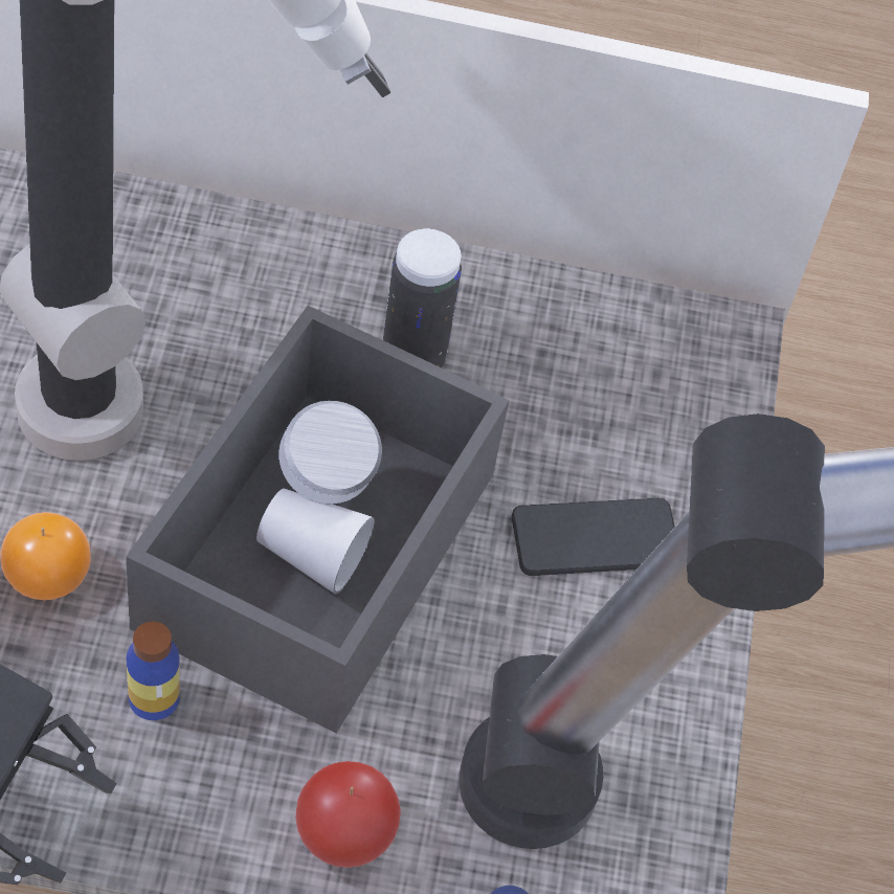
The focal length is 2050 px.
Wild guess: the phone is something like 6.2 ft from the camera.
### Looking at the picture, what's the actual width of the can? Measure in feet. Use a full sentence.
The width of the can is 0.3 ft.

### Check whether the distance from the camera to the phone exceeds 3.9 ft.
Yep.

